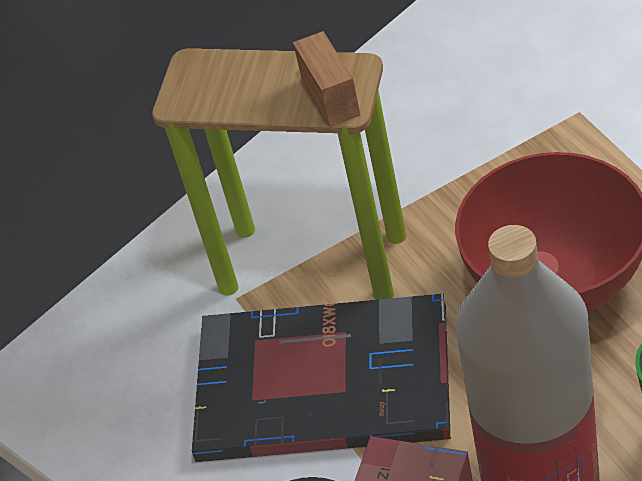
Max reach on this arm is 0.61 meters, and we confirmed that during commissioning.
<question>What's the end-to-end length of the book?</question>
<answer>0.21 meters</answer>
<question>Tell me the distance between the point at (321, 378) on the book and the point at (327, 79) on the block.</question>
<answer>0.26 meters</answer>
